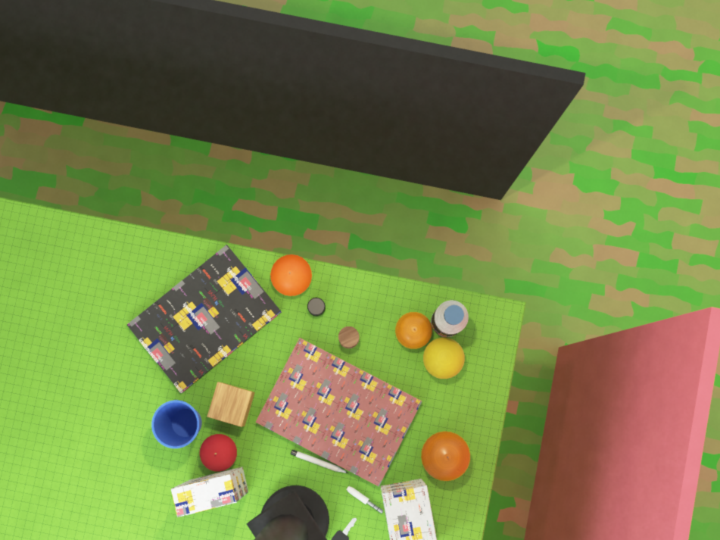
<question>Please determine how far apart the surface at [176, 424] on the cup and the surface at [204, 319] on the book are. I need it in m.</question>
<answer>0.18</answer>
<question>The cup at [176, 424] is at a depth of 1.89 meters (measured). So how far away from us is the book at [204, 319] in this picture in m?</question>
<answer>1.9</answer>
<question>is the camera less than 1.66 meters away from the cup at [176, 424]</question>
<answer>No.</answer>
